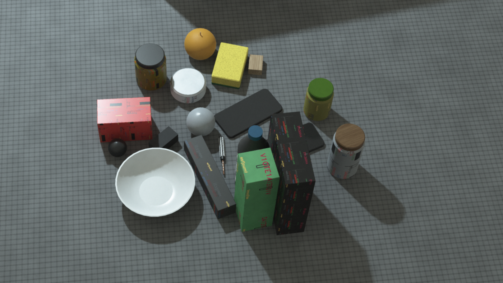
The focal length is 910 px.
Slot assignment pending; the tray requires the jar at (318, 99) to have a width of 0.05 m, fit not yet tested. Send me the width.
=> 0.06 m
